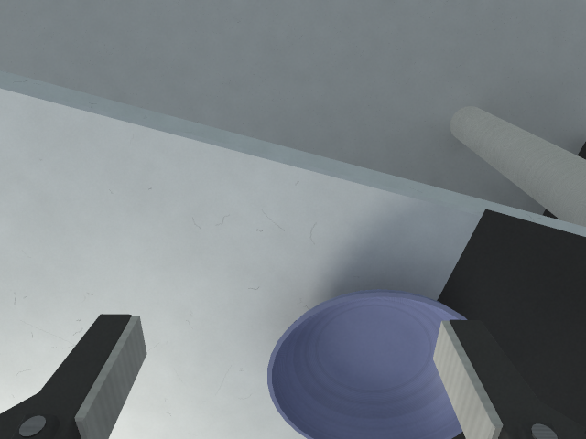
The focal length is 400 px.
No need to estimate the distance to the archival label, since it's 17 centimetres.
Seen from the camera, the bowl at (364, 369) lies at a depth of 27.6 centimetres.
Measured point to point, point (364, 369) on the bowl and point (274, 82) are 89.7 centimetres apart.
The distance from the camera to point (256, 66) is 102.4 centimetres.
